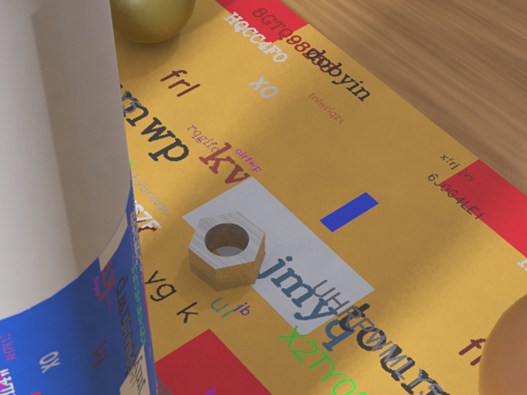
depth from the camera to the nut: 51 centimeters.
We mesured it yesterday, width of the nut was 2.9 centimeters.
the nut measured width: 2.9 centimeters.
